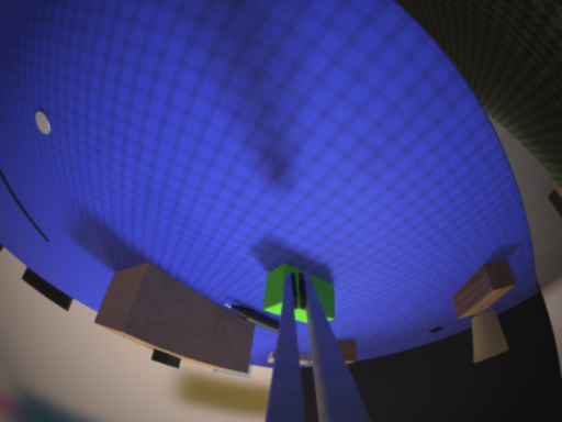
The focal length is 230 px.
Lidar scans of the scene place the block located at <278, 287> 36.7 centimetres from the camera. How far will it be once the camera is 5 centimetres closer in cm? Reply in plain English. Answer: That comes to 31.7 centimetres.
